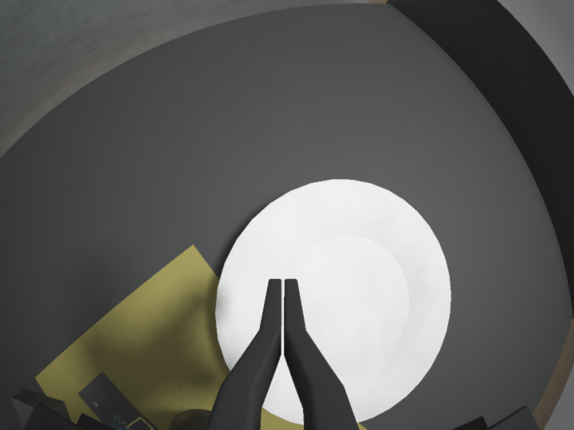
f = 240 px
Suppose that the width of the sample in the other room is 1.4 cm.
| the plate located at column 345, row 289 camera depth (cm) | 20.6 |
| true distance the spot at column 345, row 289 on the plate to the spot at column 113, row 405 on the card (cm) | 25.5 |
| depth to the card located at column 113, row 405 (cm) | 13.9 |
